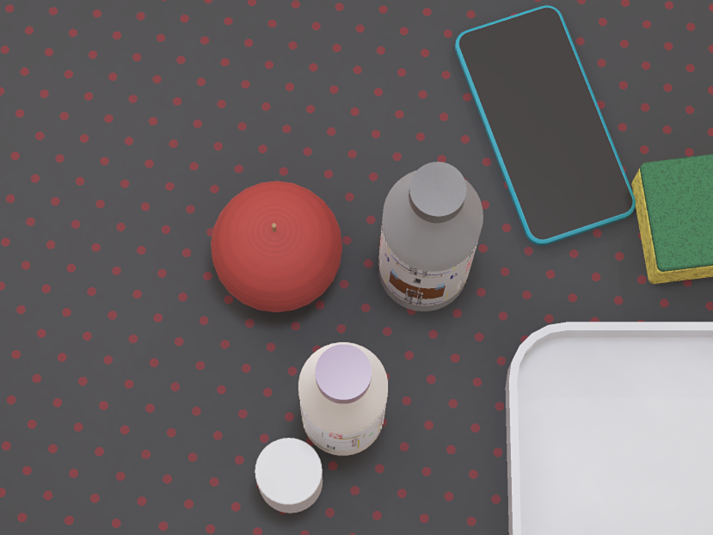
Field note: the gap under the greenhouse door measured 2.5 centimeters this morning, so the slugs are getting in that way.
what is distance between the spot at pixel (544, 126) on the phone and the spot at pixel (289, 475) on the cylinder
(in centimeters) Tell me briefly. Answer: Somewhere around 27.6 cm.
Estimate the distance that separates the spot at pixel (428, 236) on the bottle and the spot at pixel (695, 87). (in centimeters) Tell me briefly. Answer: roughly 26.1 cm
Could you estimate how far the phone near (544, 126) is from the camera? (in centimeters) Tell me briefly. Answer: 108 cm.
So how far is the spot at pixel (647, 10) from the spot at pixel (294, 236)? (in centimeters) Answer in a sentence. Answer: It comes to 29 cm.
